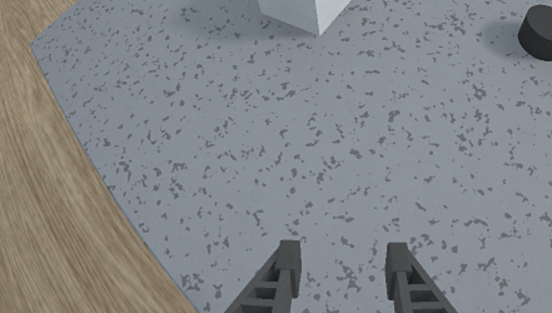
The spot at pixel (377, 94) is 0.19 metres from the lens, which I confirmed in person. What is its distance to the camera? 0.19 metres
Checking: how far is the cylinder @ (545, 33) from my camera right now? 0.169 metres
